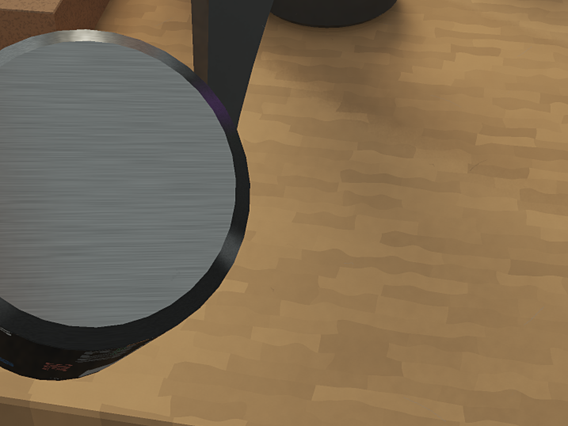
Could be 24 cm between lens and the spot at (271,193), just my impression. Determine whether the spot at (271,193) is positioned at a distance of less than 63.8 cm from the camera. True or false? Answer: True
